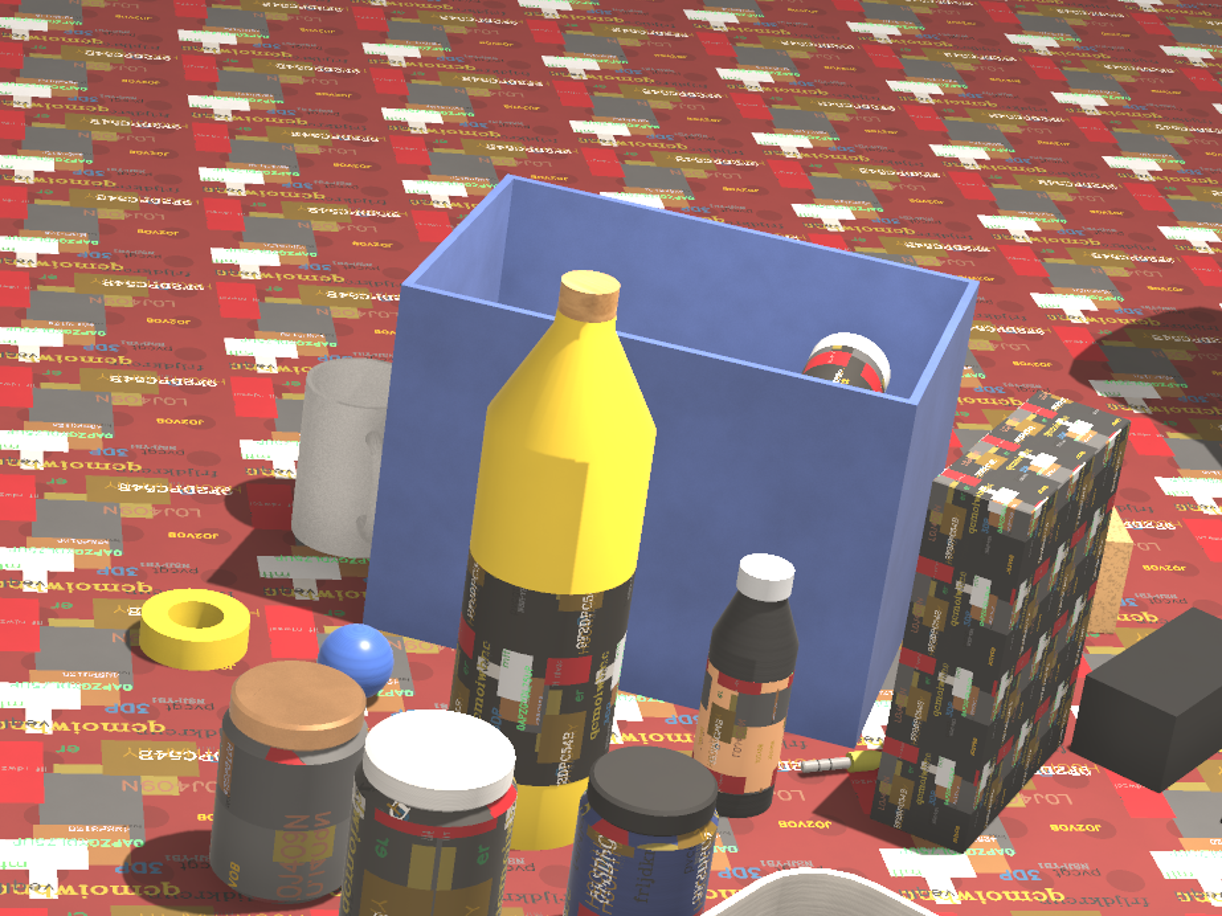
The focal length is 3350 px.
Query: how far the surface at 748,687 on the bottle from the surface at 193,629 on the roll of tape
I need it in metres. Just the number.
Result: 0.33
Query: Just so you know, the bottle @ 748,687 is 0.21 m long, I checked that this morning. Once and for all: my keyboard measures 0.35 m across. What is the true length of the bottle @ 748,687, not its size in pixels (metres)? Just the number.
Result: 0.21
